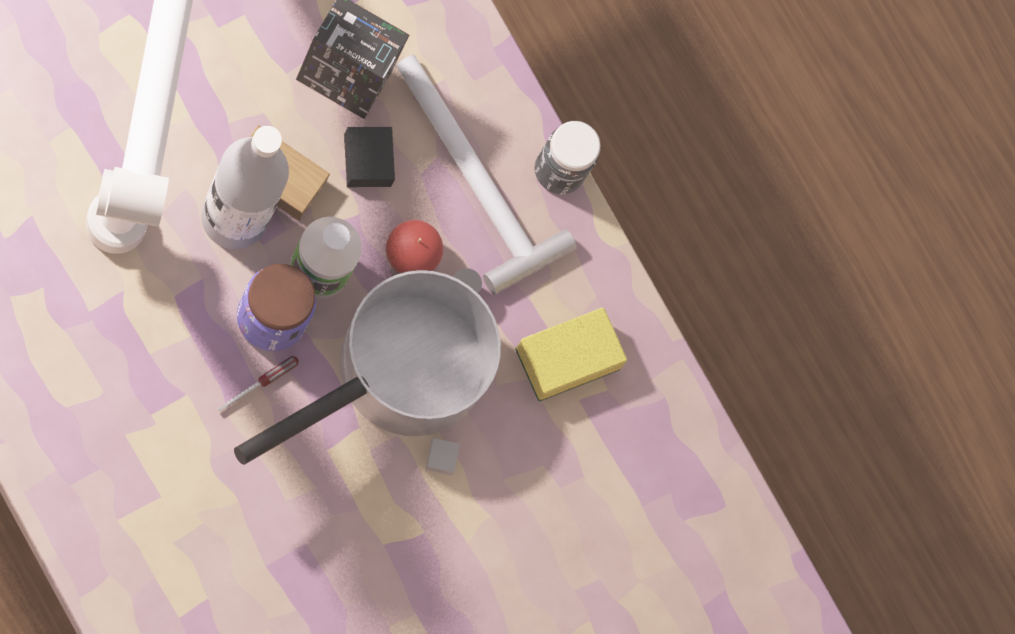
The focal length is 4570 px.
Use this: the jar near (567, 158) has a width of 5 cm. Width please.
5 cm
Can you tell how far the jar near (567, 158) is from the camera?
429 cm
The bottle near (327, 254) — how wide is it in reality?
6 cm
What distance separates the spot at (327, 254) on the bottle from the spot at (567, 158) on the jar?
25 cm
